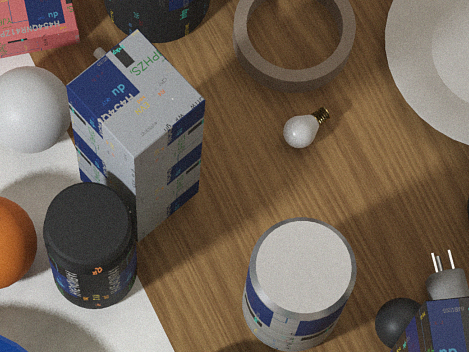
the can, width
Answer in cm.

7.1 centimetres

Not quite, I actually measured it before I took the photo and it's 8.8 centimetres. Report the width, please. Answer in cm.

8.8 centimetres

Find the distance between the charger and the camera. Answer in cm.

139.8 centimetres

